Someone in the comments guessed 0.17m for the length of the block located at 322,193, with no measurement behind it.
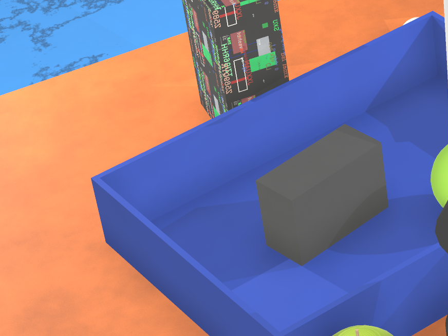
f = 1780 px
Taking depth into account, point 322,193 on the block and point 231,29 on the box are 0.2m apart.
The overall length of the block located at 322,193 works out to 0.13m.
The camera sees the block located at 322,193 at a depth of 1.59m.
